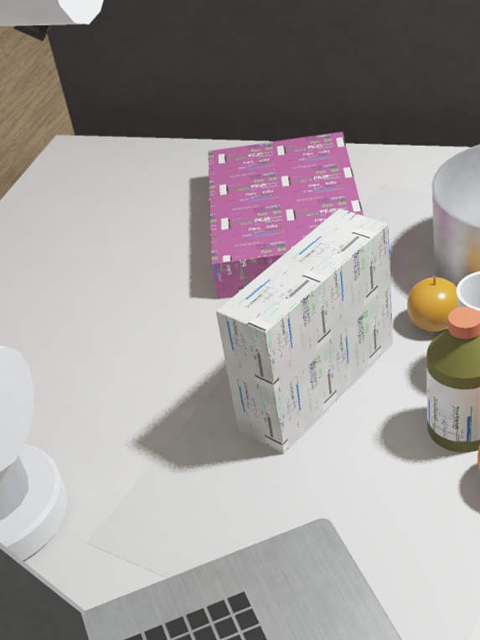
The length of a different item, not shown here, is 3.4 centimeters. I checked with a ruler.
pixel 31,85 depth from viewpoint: 372.4 centimeters
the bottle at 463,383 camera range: 87.4 centimeters
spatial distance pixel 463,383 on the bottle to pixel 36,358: 51.7 centimeters
